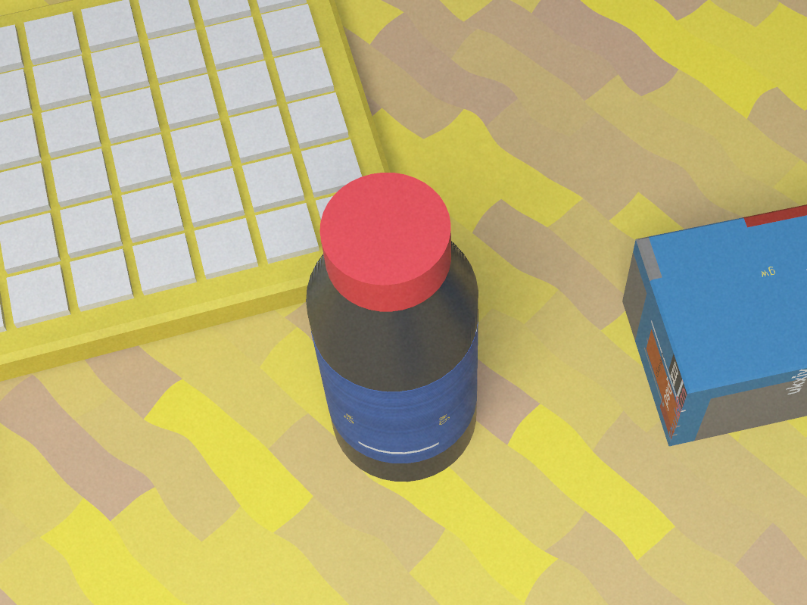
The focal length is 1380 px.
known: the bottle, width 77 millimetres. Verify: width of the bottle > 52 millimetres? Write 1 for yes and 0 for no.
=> 1
